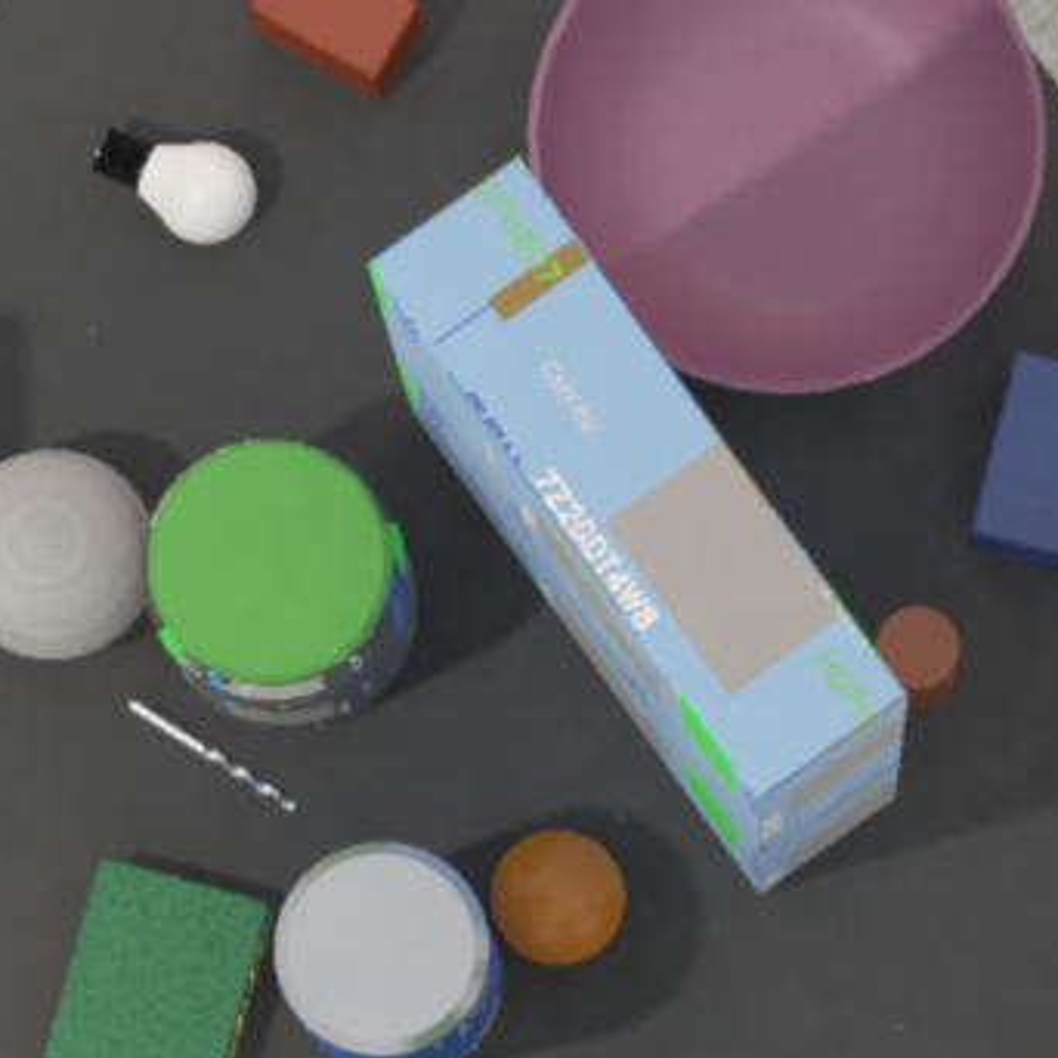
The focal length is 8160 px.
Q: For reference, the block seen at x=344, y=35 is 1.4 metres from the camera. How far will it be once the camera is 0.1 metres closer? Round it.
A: 1.3 metres
